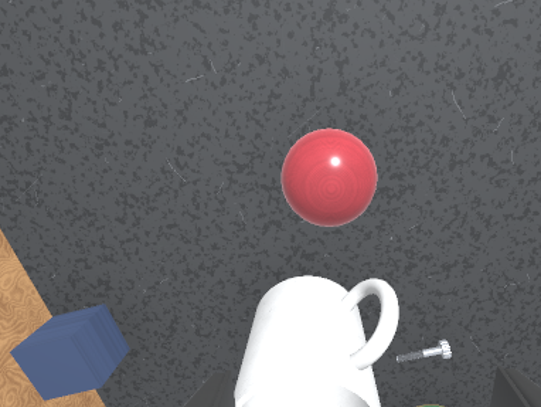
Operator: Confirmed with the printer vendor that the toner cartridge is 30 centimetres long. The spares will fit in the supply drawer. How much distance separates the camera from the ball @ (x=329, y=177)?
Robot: around 18.9 centimetres
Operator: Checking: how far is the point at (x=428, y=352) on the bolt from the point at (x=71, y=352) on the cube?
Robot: around 25.5 centimetres
